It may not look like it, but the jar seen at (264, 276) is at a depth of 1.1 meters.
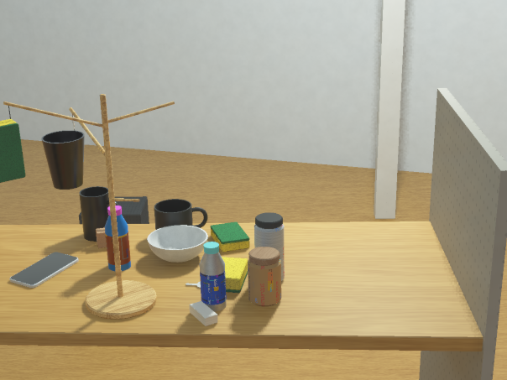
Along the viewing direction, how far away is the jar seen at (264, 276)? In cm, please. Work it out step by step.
Distance from the camera = 110.0 cm (as stated)
There's nothing to calculate: the depth is 110.0 cm.
